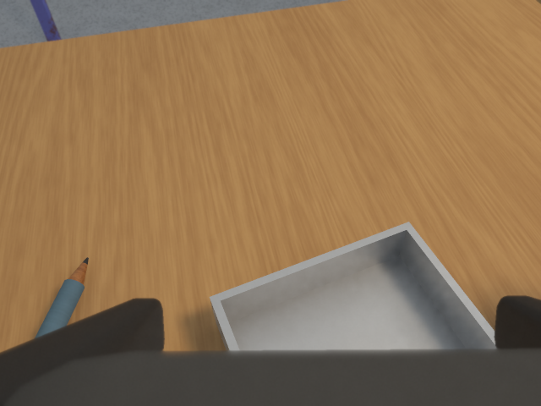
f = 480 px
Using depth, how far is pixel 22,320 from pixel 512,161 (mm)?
319
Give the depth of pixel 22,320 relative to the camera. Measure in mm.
260
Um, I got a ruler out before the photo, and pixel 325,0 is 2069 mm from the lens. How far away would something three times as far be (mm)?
6207
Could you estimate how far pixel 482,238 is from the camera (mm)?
281
